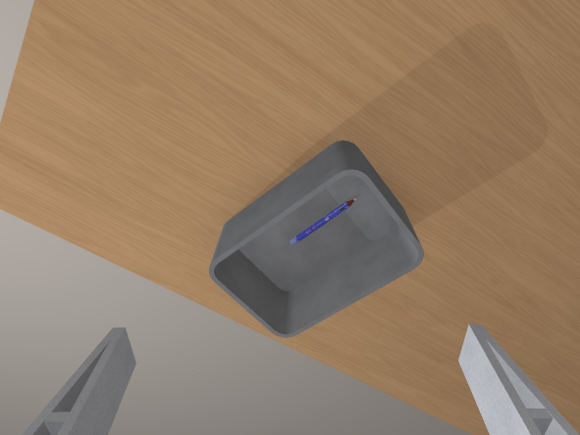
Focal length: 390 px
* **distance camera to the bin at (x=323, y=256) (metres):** 0.47
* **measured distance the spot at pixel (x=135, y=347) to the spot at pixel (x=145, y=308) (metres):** 0.26
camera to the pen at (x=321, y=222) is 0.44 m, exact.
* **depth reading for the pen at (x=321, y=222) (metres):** 0.44
